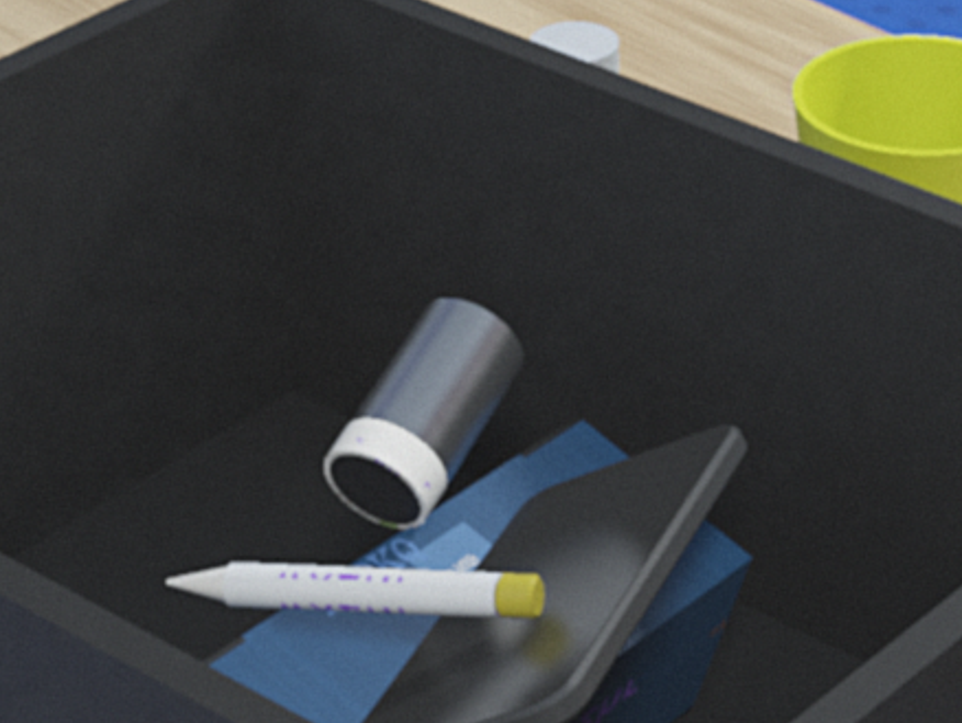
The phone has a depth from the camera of 86.3 centimetres.
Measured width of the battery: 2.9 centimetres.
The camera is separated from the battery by 87.6 centimetres.
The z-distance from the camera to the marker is 81 centimetres.
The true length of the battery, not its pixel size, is 6.2 centimetres.
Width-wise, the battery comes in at 2.9 centimetres.
